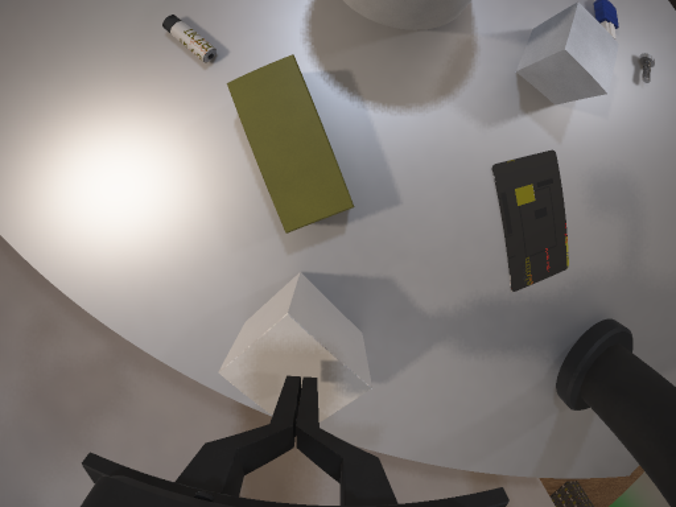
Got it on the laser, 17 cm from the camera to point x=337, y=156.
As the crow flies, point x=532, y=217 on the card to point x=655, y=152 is 17.8 cm.
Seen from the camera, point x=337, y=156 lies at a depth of 17 cm.
